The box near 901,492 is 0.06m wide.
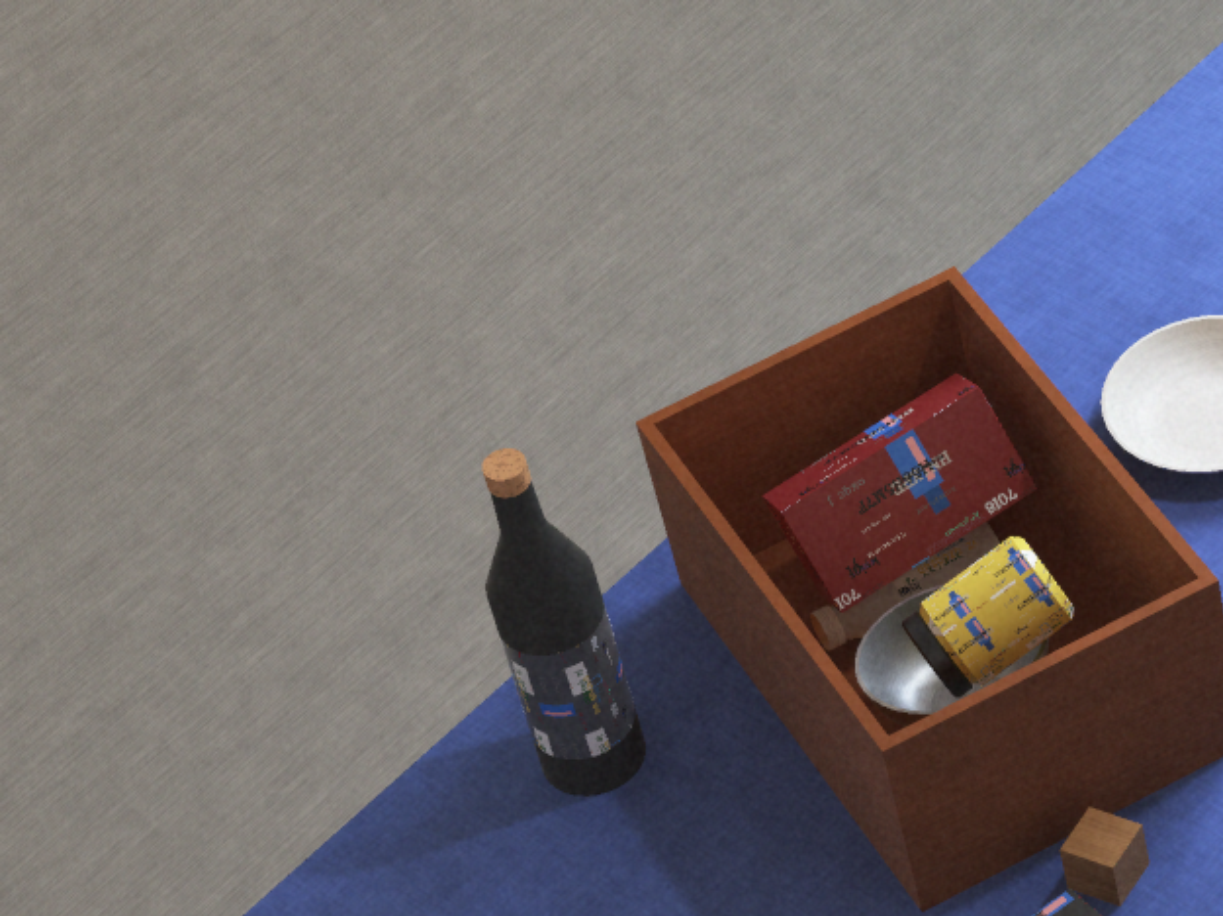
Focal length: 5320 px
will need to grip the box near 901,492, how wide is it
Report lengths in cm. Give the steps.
Actual span ≈ 6.0 cm (given)
So the width is 6.0 cm.
